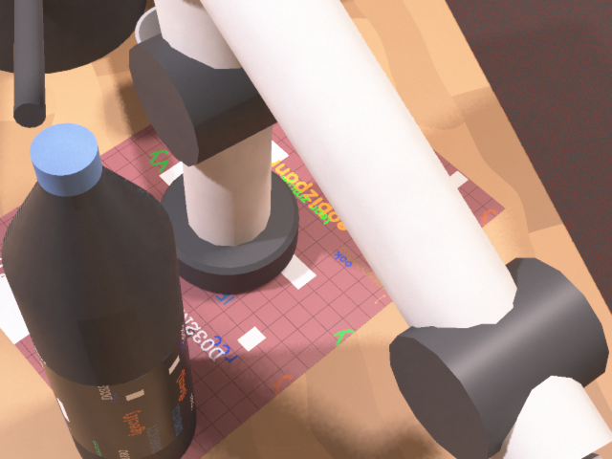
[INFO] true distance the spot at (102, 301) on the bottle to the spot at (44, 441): 10 inches
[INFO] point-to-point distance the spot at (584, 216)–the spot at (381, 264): 52 inches
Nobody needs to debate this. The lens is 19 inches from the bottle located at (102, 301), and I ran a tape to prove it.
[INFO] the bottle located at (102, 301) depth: 19 inches
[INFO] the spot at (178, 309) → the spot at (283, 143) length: 13 inches
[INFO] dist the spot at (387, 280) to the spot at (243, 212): 8 inches
